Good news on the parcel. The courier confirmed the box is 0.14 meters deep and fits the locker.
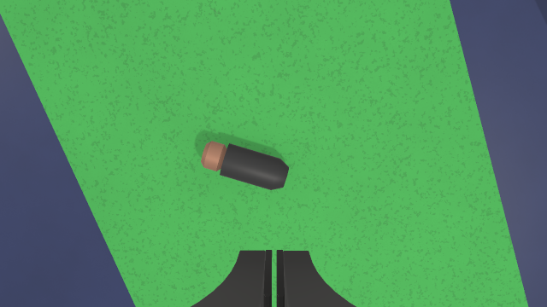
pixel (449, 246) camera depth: 0.32 meters
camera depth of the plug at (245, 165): 0.29 meters
